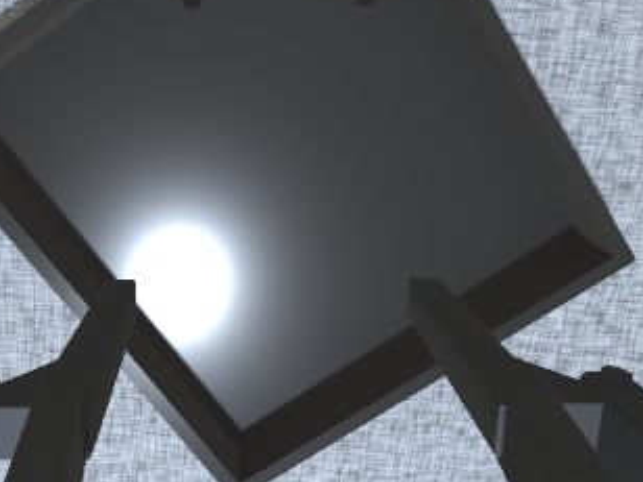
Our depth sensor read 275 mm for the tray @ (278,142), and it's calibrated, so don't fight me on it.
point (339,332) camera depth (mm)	317
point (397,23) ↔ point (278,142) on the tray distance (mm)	76
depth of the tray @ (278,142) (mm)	275
